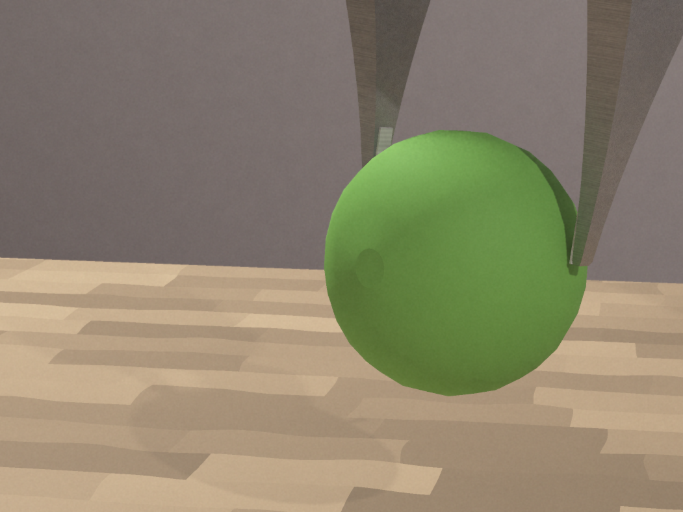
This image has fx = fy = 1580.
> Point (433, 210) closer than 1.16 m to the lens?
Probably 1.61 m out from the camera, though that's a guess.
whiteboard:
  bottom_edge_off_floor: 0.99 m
yes
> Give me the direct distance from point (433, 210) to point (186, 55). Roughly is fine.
~3.08 m
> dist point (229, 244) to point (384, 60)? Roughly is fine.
~3.03 m
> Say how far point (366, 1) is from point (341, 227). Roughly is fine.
~0.07 m
